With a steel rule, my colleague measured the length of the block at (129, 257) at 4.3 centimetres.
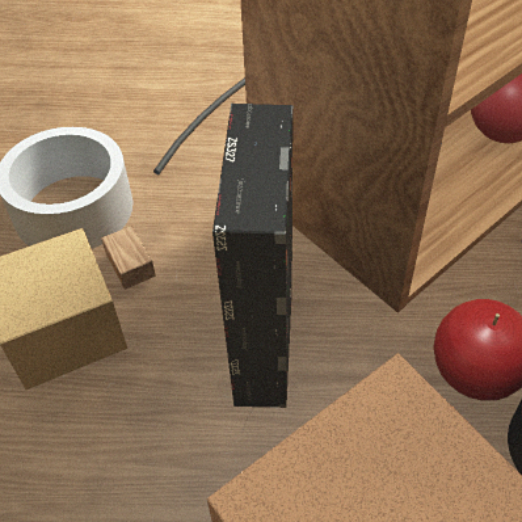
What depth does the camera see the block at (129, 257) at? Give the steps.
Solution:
Physical size ≈ 4.3 cm (from the question)
Endpoints: (116, 233), (141, 282)
Apparent size = √((141 - 116)² + (282 - 233)²) = 55 px
Focal length ≈ 720 px
Depth = focal length · physical size / apparent size = 720 · 4.3 / 55 = 56.3 cm
